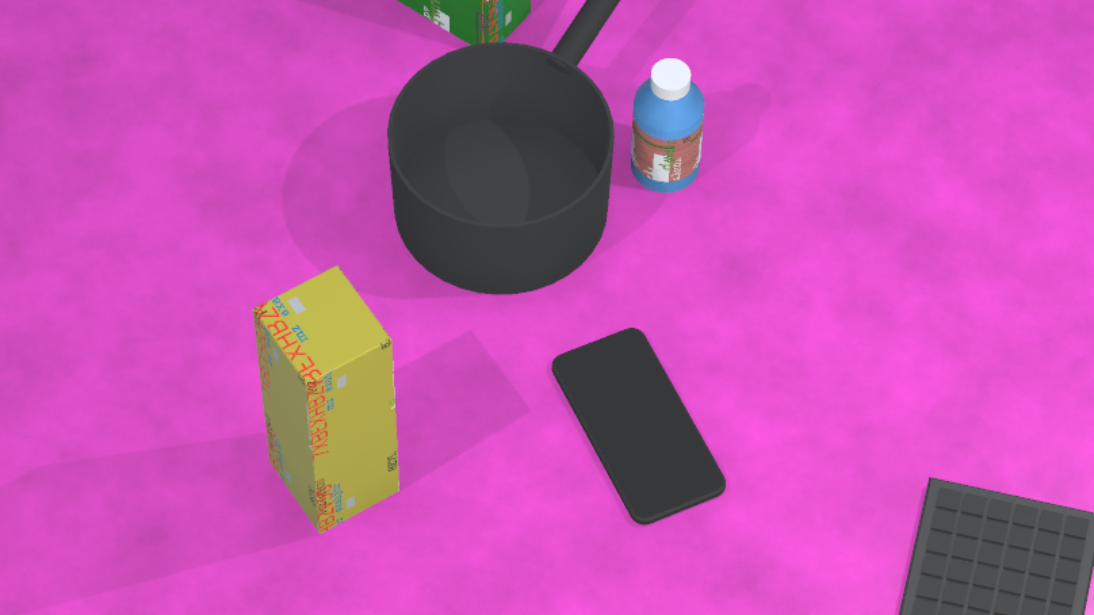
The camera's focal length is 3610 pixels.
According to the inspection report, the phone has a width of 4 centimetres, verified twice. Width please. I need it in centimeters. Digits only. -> 4
